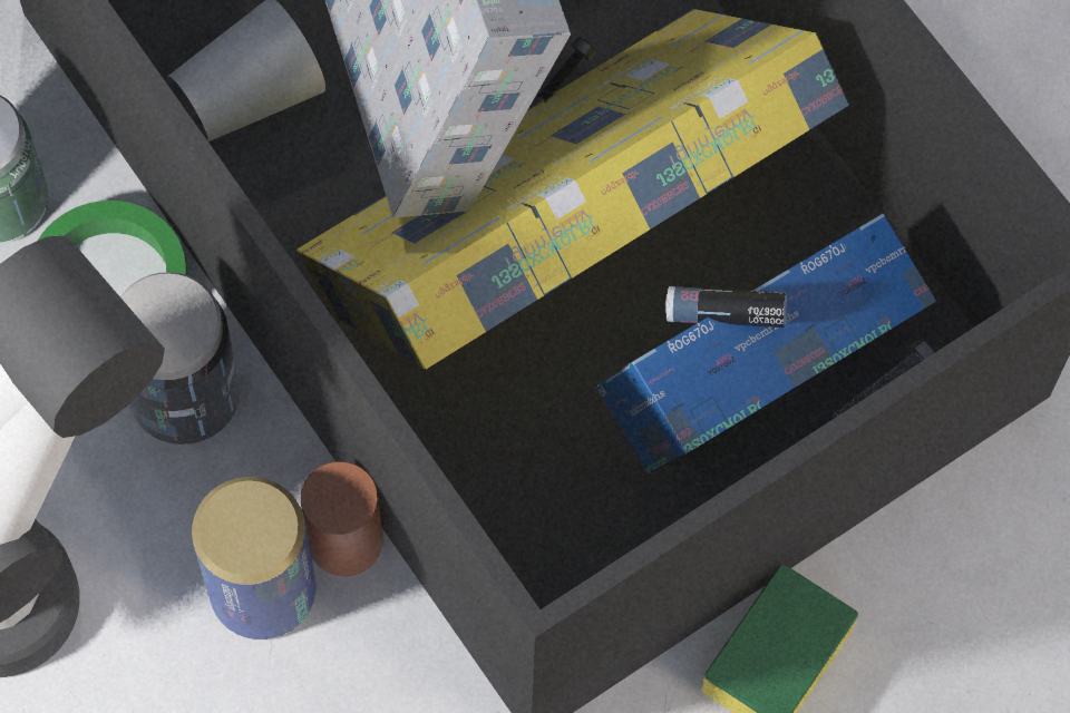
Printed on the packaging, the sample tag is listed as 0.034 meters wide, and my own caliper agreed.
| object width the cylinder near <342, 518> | 0.04 meters |
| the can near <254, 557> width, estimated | 0.06 meters |
